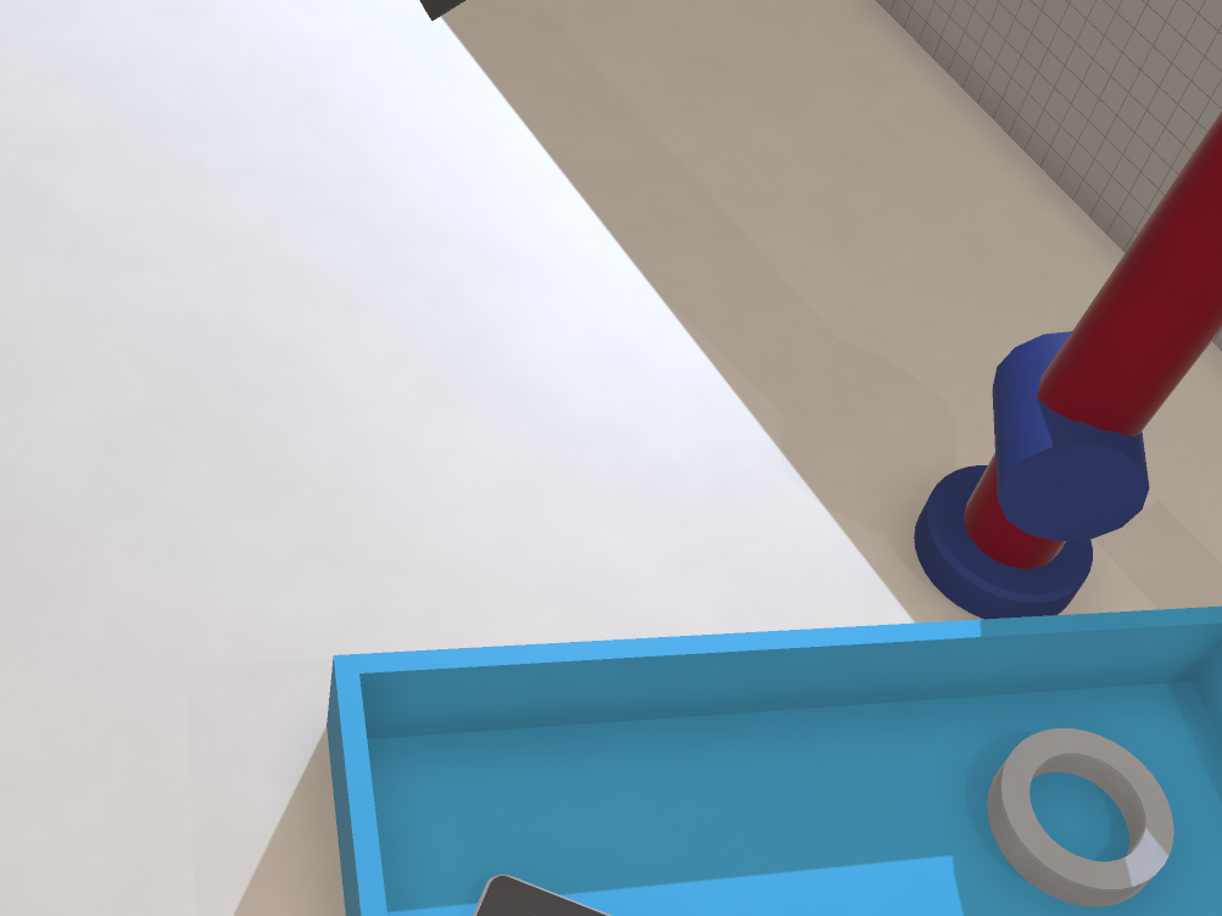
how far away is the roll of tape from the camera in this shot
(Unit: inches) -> About 39 inches.
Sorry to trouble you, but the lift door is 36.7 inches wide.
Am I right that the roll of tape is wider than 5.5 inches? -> nope
